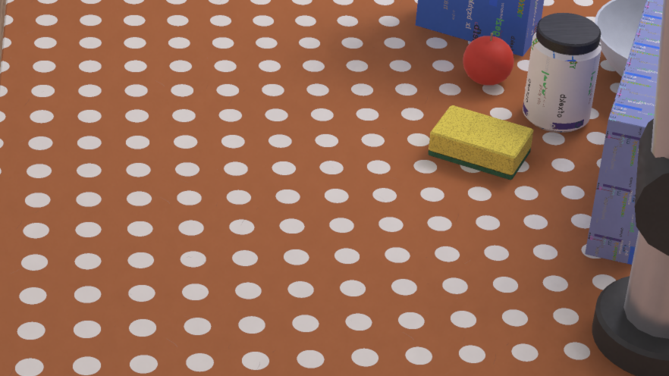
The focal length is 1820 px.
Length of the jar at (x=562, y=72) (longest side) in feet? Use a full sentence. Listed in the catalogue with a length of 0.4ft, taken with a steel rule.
The true length of the jar at (x=562, y=72), not its pixel size, is 0.4ft.
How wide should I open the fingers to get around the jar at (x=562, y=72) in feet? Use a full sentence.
The jar at (x=562, y=72) has a width of 0.2ft.
